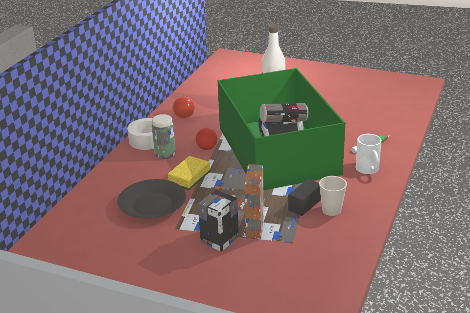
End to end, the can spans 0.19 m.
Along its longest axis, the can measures 0.19 m.
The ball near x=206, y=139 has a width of 0.09 m.
